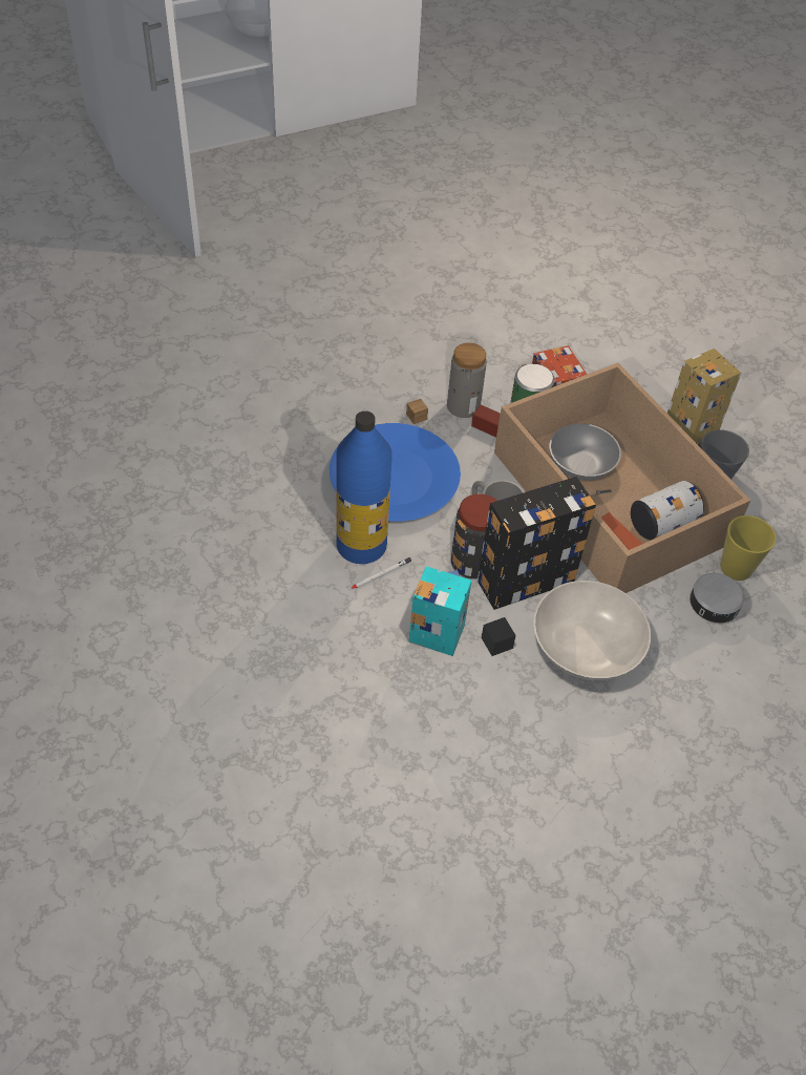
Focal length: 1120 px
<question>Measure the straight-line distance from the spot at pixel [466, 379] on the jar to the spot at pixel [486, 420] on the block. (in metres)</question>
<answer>0.09</answer>
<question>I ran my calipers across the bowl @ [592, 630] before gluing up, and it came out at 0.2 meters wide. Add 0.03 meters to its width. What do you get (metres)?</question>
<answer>0.23</answer>
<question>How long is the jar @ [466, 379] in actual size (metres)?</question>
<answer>0.16</answer>
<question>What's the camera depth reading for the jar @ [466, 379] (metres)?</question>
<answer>2.21</answer>
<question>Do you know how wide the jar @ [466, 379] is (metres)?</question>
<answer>0.07</answer>
